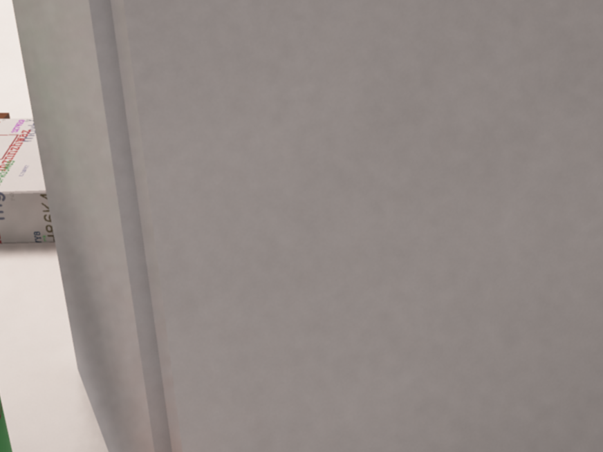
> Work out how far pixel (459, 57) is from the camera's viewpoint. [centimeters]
Approx. 26.3 centimetres.
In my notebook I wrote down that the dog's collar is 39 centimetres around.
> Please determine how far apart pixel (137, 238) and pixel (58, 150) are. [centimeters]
Approx. 9.9 centimetres.
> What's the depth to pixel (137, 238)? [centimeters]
Approx. 27 centimetres.
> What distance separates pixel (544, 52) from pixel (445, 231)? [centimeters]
Approx. 4.9 centimetres.
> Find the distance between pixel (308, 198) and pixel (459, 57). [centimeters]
Approx. 4.7 centimetres.
